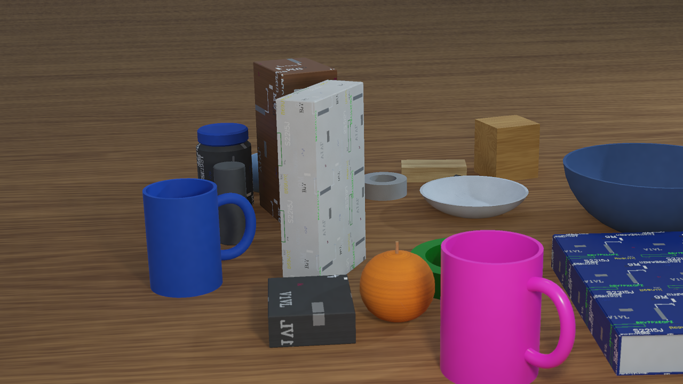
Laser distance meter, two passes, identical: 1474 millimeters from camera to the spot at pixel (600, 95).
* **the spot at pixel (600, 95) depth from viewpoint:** 1474 millimeters
